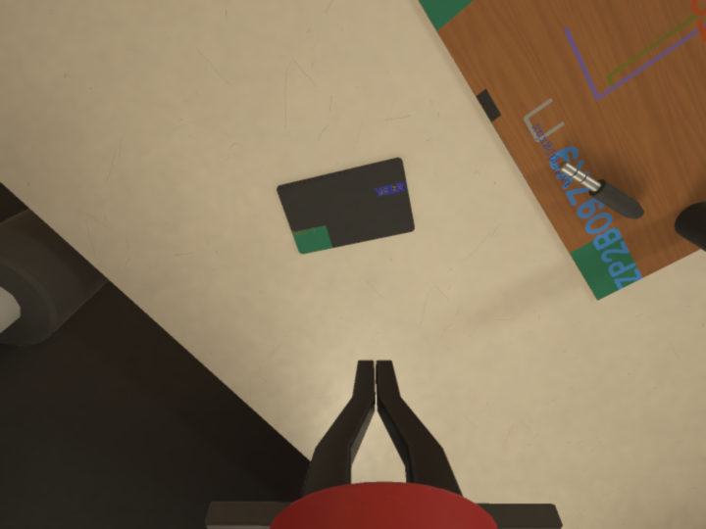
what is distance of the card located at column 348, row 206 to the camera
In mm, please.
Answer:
approx. 265 mm
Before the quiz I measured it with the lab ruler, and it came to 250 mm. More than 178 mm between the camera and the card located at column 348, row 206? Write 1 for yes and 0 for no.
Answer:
1
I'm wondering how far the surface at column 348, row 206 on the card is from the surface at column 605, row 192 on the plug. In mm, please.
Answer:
approx. 153 mm
